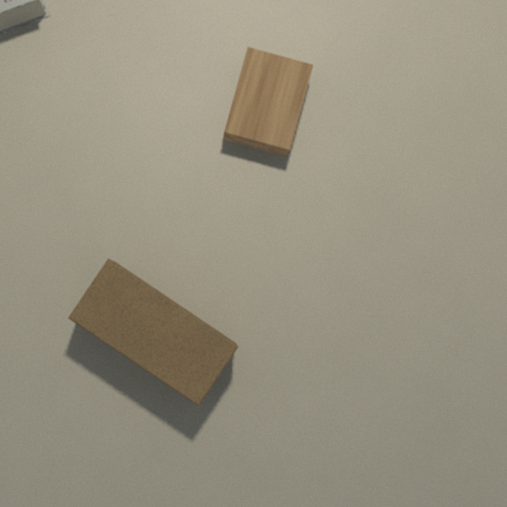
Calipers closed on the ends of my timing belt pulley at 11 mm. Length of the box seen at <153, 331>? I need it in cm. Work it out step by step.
Depth ≈ 38.6 cm
Edge pixels: (88, 287), (219, 375)
Size in the image = √((219 − 88)² + (375 − 287)²) = 158 px
Focal length ≈ 740 px
Physical size = depth × size in the image / focal length = 38.6 × 158 / 740 = 8.2 cm
